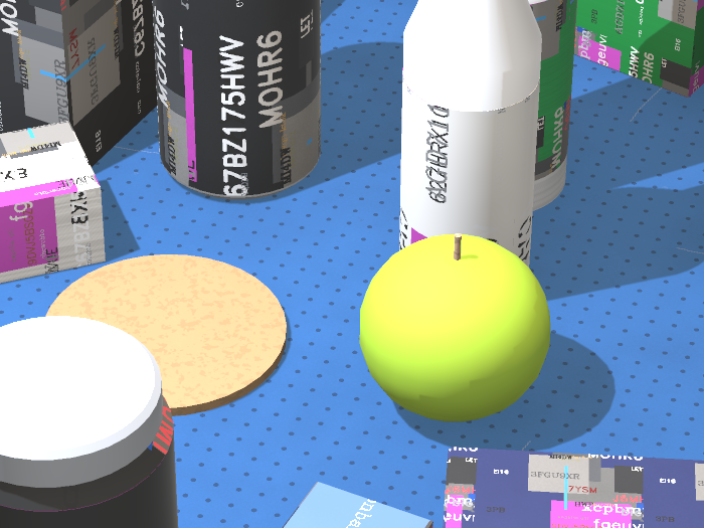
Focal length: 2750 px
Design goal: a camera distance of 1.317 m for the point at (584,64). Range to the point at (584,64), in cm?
118.5 cm.
